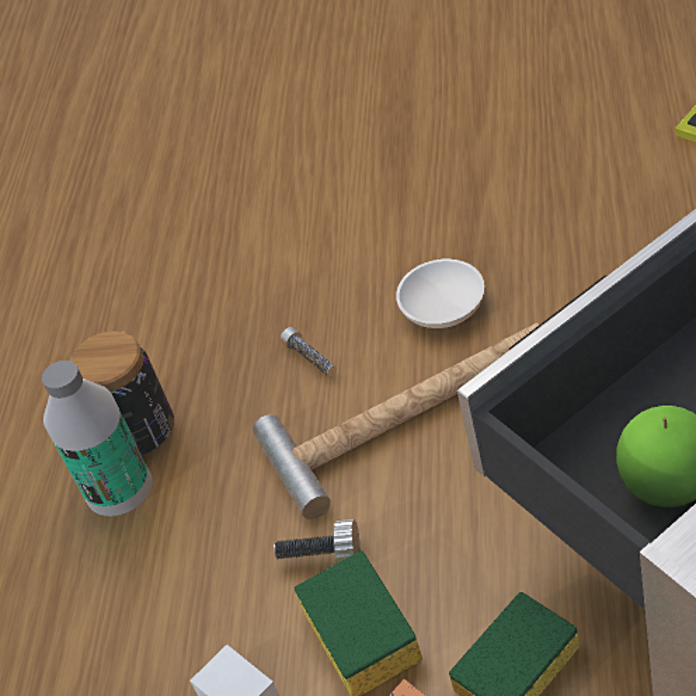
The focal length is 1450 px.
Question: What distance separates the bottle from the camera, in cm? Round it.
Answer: 122 cm

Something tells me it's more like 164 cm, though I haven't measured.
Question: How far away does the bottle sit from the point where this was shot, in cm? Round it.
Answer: 122 cm

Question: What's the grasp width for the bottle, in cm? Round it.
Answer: 6 cm

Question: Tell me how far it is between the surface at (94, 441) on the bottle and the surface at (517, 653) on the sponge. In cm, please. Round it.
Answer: 40 cm

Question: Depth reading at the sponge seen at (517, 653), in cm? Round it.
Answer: 111 cm

